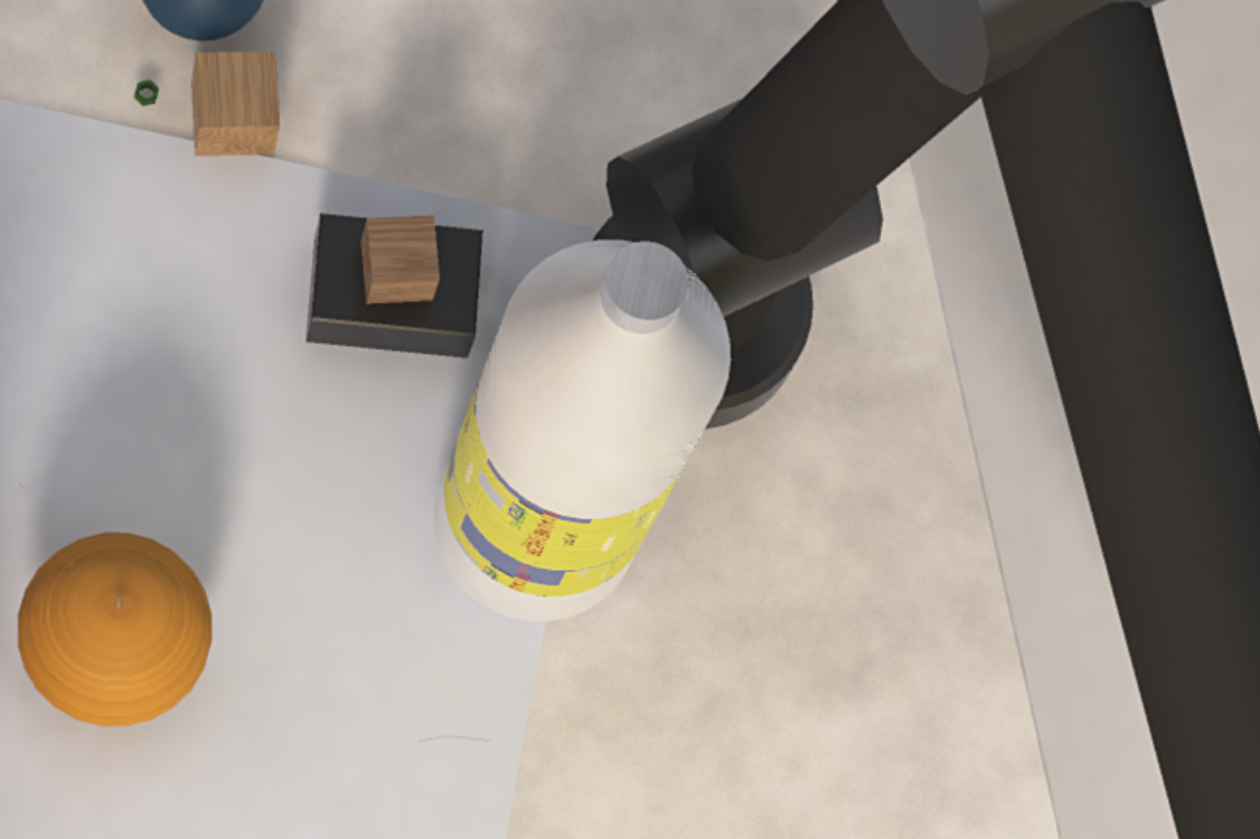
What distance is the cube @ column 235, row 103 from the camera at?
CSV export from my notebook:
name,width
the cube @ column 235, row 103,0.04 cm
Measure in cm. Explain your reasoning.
0.04 cm can't be right, so I'll go by the picture.
Physical size ~ 3.6 cm
Endpoints: (193, 104), (277, 102)
Apparent size = sqrt((277 - 193)**2 + (104 - 102)**2) = 84 px
Focal length ~ 4420 px
Distance from the camera = focal length * physical size / apparent size = 4420 * 3.6 / 84 = 189.4 cm
